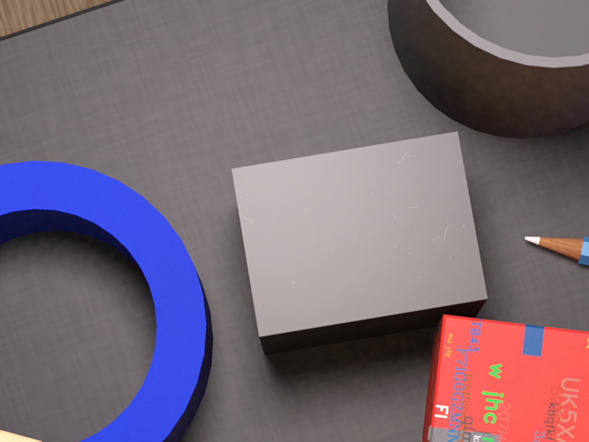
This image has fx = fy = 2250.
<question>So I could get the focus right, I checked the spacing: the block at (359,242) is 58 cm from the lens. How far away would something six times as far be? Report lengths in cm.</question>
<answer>348</answer>
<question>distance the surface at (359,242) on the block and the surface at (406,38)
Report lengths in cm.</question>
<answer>6.2</answer>
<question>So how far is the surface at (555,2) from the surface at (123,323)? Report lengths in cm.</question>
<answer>15.2</answer>
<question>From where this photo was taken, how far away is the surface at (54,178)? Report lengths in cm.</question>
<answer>59.7</answer>
